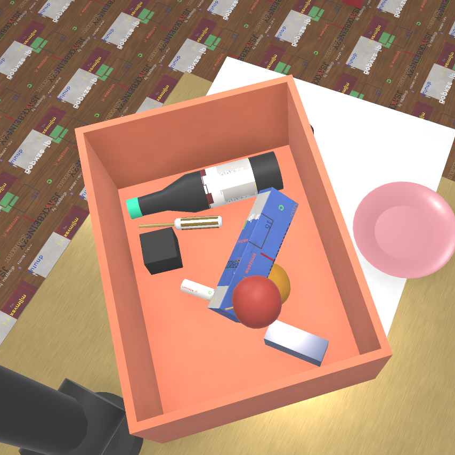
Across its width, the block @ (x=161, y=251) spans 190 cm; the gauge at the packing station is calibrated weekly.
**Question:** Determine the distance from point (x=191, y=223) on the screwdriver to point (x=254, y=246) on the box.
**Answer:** 16 cm

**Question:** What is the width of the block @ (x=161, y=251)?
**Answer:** 190 cm can't be right. It looks like about 5 cm.

